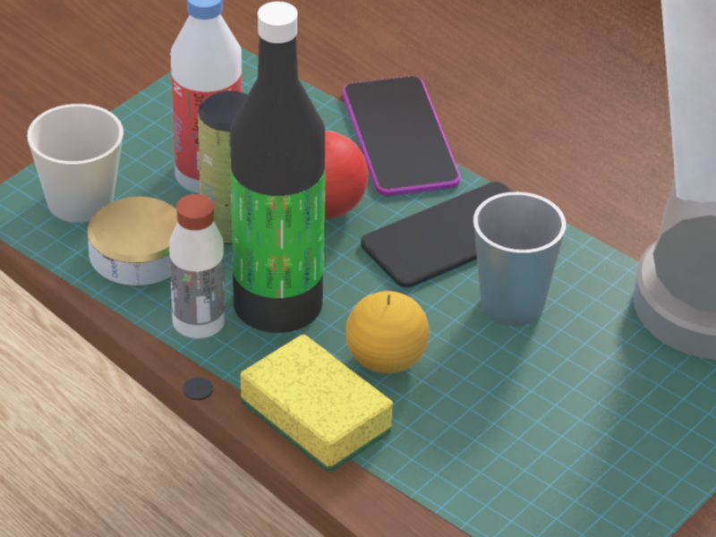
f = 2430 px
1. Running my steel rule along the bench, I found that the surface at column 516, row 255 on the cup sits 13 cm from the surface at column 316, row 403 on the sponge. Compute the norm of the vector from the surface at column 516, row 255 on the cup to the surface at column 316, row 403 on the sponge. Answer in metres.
0.13m
